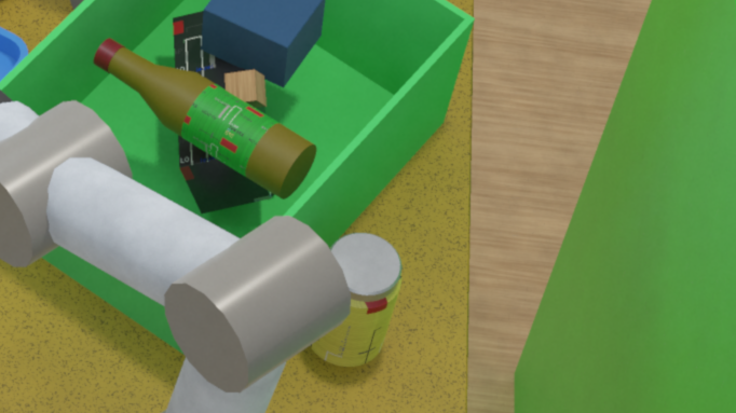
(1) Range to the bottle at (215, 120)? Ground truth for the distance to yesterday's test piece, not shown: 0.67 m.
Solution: 3.09 m
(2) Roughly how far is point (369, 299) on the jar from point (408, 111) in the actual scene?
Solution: 0.23 m
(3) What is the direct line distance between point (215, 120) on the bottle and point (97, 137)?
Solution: 0.31 m
